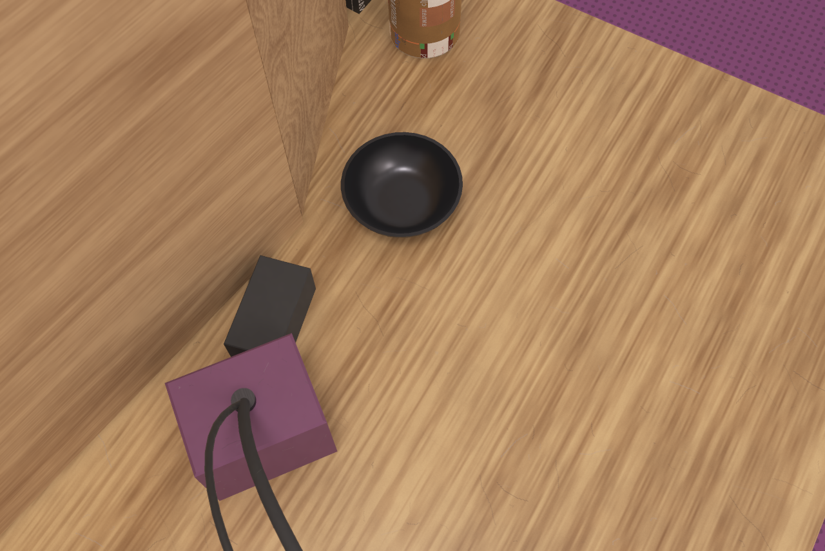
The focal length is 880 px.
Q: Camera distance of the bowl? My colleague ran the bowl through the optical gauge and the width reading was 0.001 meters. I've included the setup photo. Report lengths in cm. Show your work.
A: 0.001 meters can't be right, so I'll go by the picture.
Actual span ≈ 10.0 cm
Edge pixels: (341, 185), (462, 185)
Apparent span = 462 - 341 = 121 px
Depth = focal length × actual span / apparent span = 880 × 10.0 / 121 = 72.7 cm
